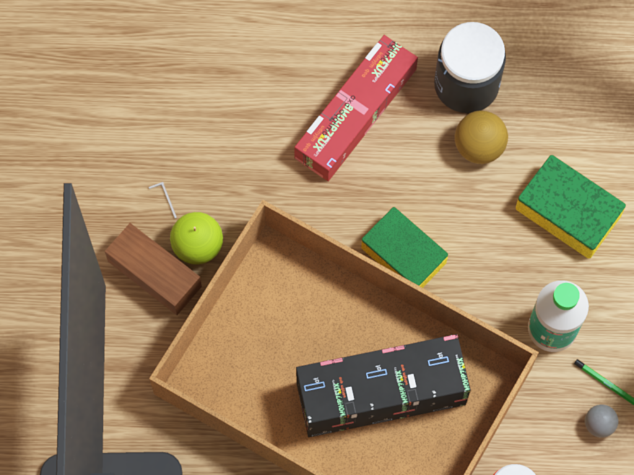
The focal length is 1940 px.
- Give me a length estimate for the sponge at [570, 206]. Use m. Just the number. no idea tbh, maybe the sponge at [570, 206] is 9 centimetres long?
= 0.11
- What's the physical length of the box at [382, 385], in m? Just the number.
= 0.2
